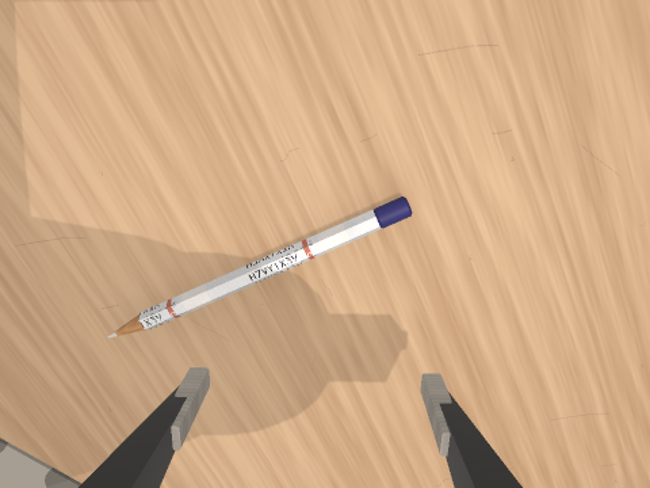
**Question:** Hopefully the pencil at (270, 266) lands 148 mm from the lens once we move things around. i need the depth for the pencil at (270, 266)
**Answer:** 182 mm.

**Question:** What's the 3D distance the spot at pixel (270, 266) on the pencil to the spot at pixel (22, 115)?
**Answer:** 116 mm.

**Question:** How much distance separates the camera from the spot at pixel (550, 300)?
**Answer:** 195 mm.

